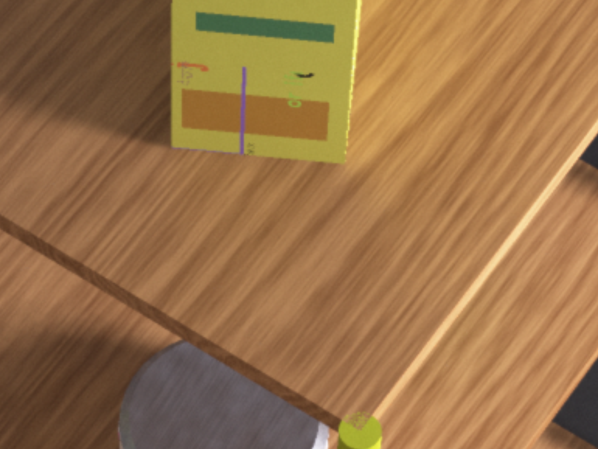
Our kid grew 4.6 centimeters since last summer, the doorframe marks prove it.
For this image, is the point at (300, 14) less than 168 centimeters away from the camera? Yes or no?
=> yes
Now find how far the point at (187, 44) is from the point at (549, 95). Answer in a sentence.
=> In the real scene, the point at (549, 95) and the point at (187, 44) are separated by 15 centimeters, point to point.
